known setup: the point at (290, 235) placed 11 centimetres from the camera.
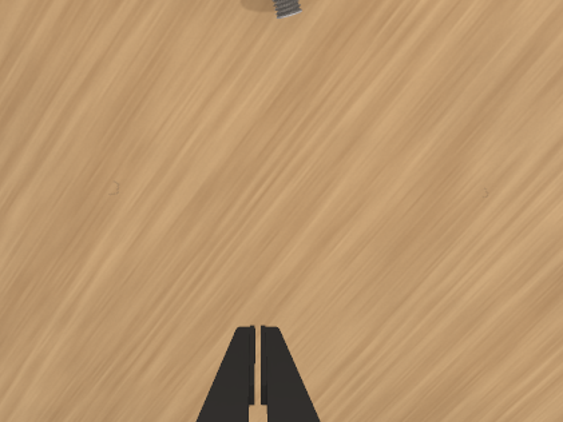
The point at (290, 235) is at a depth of 11 centimetres.
